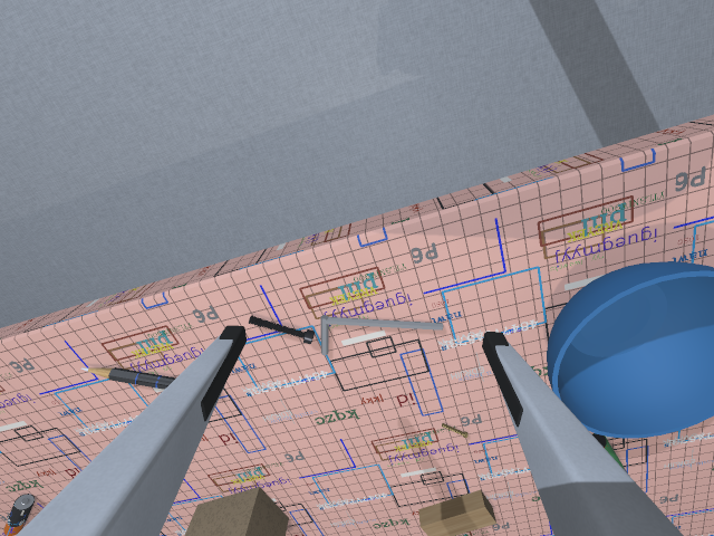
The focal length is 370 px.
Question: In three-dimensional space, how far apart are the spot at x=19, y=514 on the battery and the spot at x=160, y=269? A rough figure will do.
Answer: 78 cm

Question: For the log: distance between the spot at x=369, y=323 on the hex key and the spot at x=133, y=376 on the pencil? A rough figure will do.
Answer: 18 cm

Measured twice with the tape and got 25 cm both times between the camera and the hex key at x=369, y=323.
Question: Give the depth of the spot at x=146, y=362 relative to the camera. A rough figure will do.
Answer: 28 cm

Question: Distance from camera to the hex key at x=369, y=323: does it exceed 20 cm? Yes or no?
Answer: yes

